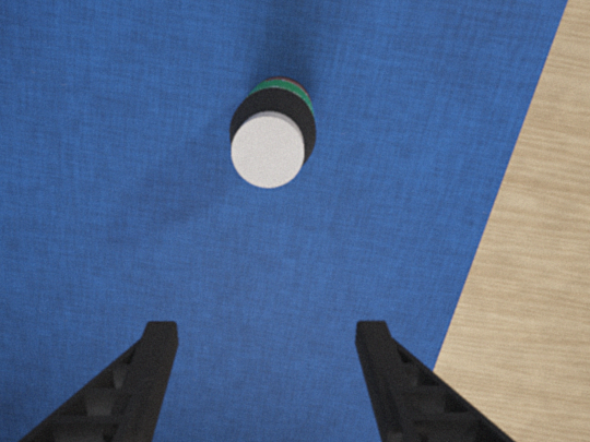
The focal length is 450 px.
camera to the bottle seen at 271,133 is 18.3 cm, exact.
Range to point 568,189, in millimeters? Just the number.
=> 1166
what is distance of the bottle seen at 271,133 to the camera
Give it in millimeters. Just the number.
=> 183
